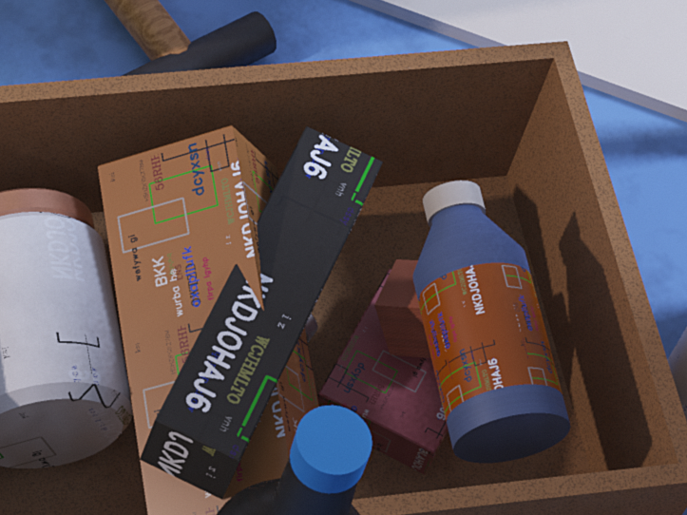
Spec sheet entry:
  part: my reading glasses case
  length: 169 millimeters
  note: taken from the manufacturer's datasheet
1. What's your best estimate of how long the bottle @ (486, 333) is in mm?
around 143 millimeters
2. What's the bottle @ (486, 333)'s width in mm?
around 57 millimeters
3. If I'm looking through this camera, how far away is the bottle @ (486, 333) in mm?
around 1163 millimeters
